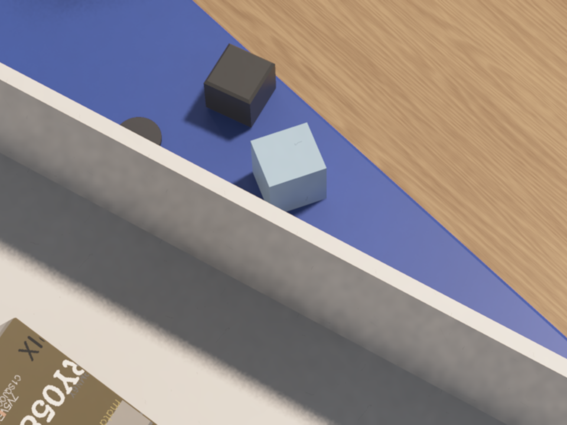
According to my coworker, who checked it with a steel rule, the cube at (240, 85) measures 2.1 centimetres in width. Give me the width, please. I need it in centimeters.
2.1 centimetres
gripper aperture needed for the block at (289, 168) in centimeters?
Approx. 2.2 centimetres
